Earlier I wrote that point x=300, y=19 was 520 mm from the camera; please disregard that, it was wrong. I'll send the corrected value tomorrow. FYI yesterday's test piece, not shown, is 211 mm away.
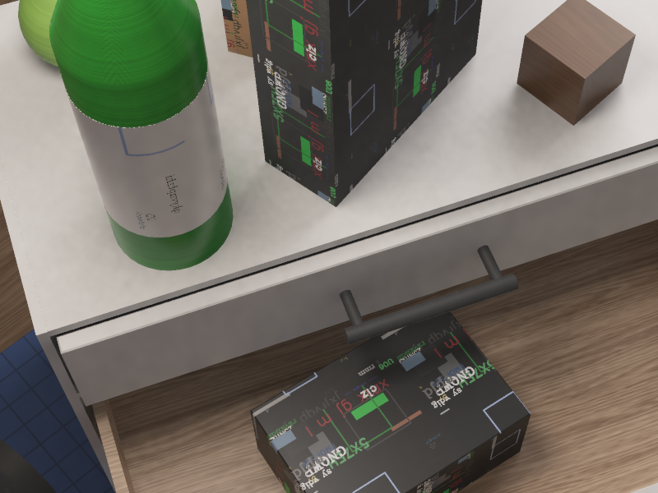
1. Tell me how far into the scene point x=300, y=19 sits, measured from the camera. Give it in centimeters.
65.9
